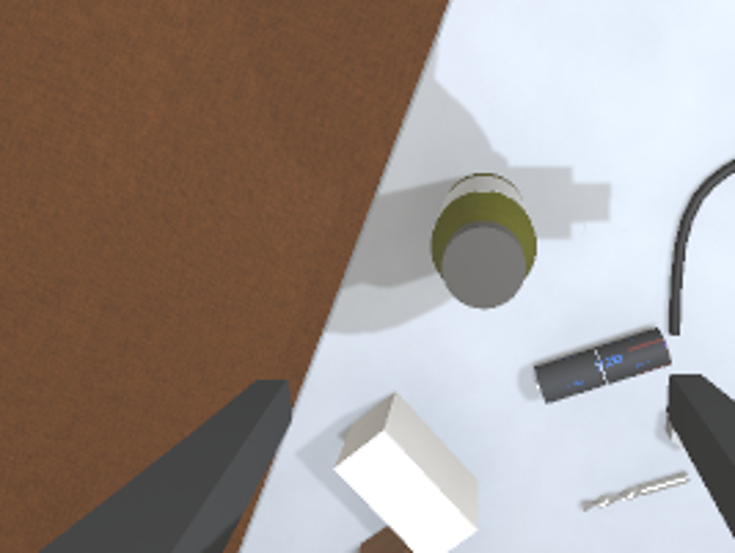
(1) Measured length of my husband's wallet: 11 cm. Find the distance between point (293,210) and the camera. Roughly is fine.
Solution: 135 cm
